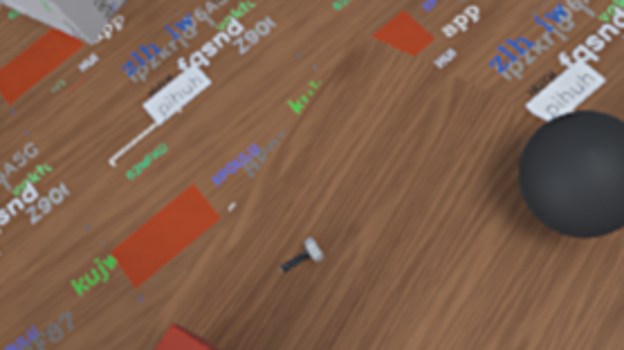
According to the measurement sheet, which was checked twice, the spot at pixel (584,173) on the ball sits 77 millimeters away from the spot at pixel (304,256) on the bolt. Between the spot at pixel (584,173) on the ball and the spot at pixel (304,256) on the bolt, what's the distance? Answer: 77 millimeters
